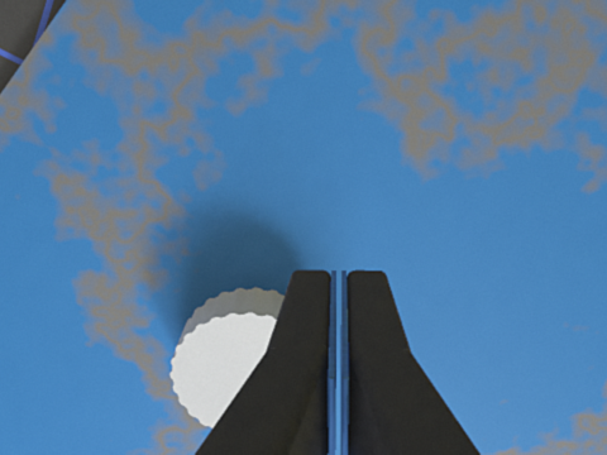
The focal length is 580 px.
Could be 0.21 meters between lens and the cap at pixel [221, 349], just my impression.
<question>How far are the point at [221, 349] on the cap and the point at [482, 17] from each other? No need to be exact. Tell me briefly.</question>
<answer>0.1 meters or so.</answer>
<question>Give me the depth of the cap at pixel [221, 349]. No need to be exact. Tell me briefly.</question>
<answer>Approximately 0.16 meters.</answer>
